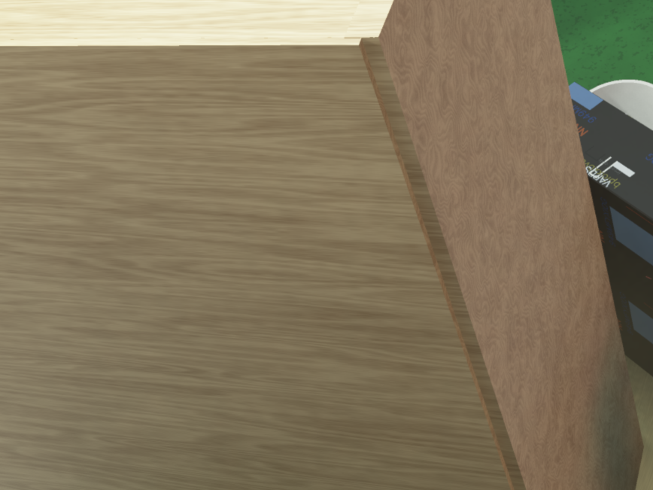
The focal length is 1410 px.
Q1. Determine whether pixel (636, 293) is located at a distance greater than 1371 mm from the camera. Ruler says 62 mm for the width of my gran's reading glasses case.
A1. no

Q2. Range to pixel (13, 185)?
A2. roughly 644 mm

